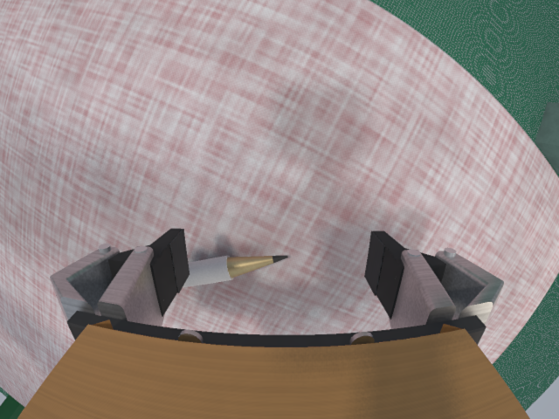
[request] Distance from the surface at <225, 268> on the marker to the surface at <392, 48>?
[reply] approx. 15.3 centimeters
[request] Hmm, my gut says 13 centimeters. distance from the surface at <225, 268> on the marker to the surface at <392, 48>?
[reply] approx. 15.3 centimeters
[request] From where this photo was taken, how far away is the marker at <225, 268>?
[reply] approx. 14.4 centimeters
